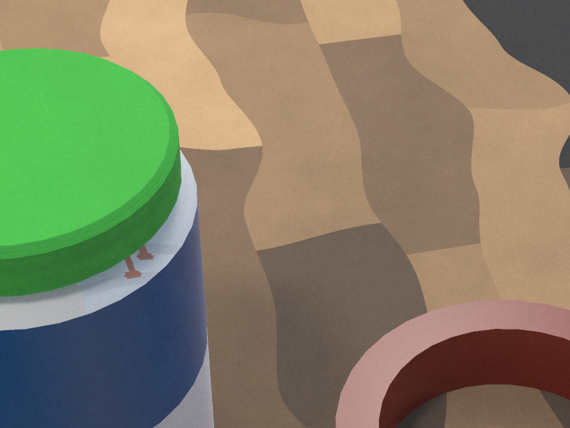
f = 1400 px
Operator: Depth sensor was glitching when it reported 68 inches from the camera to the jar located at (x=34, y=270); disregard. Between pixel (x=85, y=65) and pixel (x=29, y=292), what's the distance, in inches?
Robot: 2.7 inches
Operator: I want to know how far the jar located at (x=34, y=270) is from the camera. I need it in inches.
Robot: 11.8 inches
